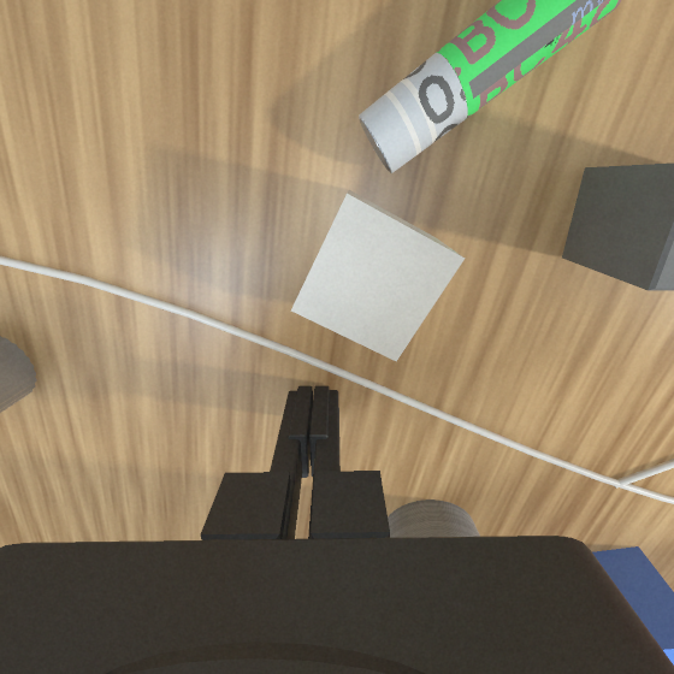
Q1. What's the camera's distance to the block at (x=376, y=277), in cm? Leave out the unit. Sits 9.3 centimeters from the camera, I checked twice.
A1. 9.3

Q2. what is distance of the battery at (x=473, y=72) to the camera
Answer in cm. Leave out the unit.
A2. 8.7

